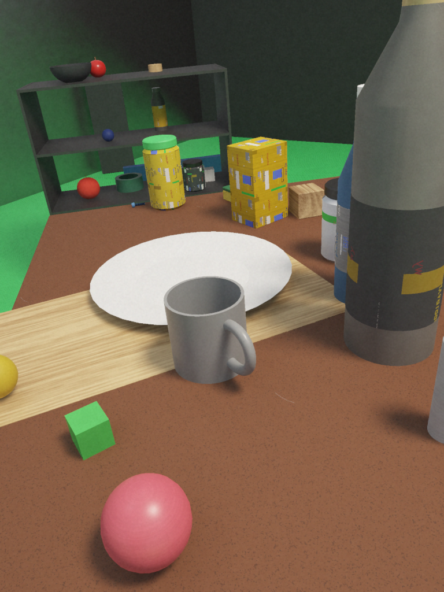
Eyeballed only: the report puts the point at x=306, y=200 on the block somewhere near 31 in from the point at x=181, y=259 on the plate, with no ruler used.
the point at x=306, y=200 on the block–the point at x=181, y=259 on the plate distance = 10 in
